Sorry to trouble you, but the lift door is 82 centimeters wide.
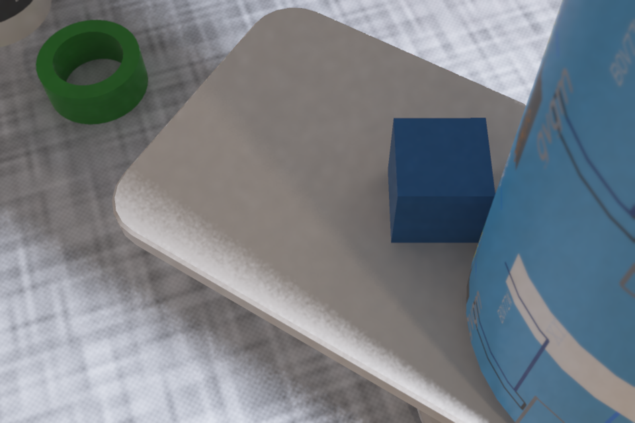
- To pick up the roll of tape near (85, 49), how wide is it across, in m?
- Something like 0.045 meters.
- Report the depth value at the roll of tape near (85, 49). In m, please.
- The roll of tape near (85, 49) sits about 0.374 meters away.
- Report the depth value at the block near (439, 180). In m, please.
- 0.201 meters, roughly.
